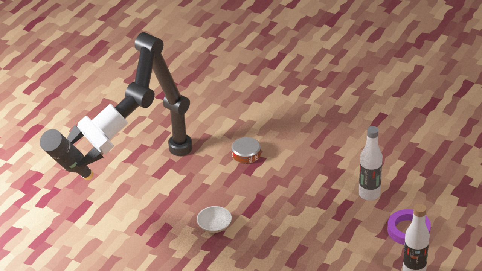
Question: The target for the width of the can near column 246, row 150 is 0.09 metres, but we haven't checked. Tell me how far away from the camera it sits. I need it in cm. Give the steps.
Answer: Real span ≈ 8.3 cm
Opposite edges: (231, 150), (260, 150)
Apparent span = 260 − 231 = 29 px
Focal length ≈ 1140 px
Depth = focal length × real span / apparent span = 1140 × 8.3 / 29 = 326.3 cm
